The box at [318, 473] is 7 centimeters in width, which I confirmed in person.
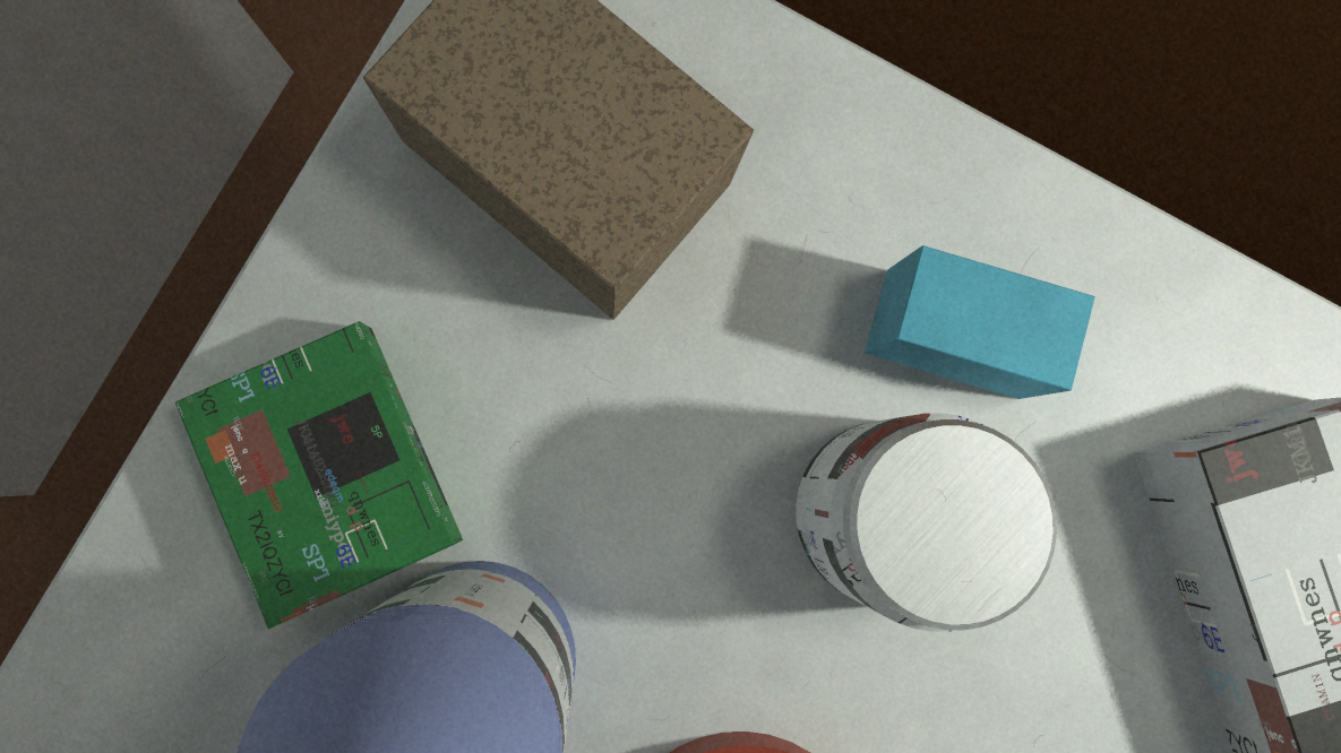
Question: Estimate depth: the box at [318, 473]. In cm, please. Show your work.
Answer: Actual size ≈ 7.0 cm (from the question)
Edges: (221, 514), (415, 431)
Apparent size = √((415 − 221)² + (514 − 431)²) = 211 px
Focal length ≈ 1220 px
Depth = focal length × actual size / apparent size = 1220 × 7.0 / 211 = 40.5 cm
